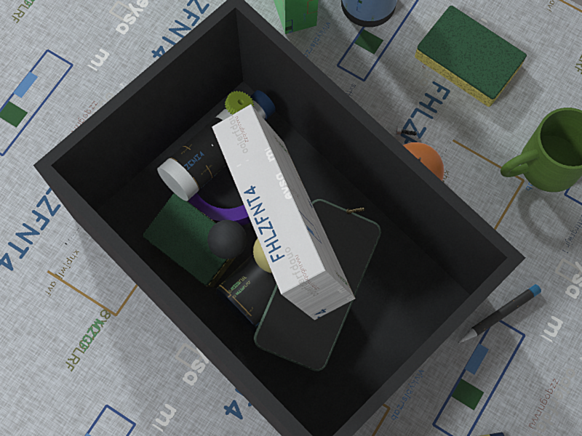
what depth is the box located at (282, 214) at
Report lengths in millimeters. 785
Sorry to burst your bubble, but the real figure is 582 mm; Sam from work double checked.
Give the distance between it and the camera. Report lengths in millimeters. 582
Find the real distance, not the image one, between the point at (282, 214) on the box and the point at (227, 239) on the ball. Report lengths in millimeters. 106
